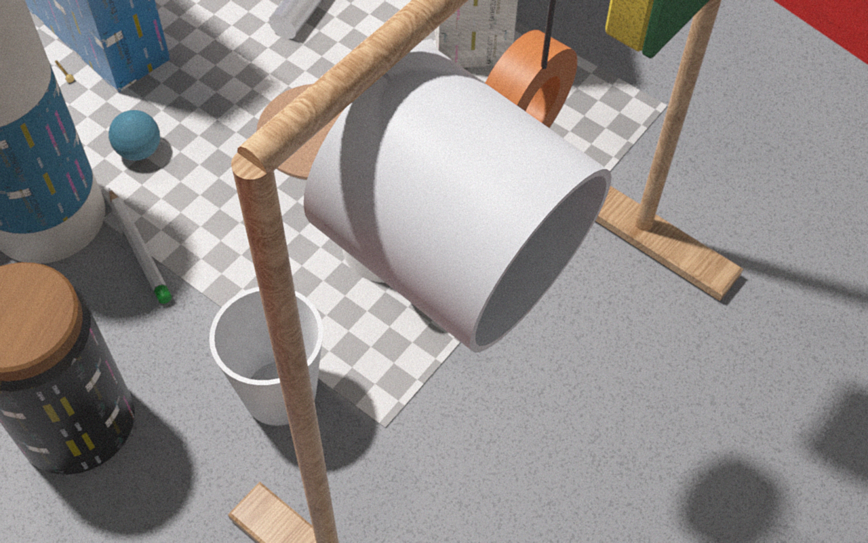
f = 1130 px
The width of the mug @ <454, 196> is 7.8 centimetres.
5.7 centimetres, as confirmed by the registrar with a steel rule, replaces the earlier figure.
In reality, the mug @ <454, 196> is 5.7 centimetres wide.
